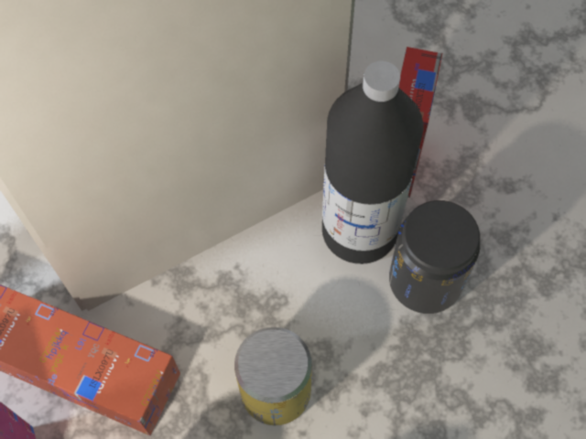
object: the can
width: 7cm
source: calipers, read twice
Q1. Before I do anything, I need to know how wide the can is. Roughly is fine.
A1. Using the given value, 7cm.

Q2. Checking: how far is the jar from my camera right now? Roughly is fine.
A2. 88cm from the camera.

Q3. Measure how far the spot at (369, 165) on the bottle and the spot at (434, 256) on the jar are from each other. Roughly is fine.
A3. 13cm

